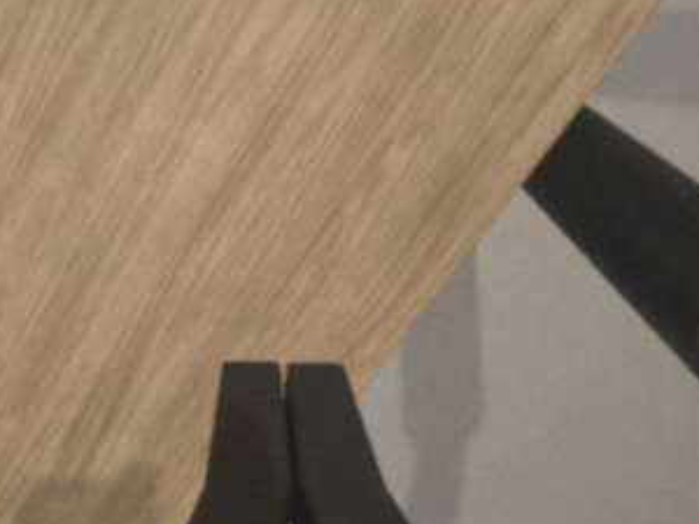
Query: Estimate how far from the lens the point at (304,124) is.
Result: 44.9 cm
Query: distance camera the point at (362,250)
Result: 48.6 cm
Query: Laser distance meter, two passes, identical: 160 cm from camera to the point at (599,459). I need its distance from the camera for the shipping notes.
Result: 160 cm
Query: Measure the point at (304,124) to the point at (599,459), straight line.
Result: 130.5 cm
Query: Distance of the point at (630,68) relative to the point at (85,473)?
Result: 102 cm
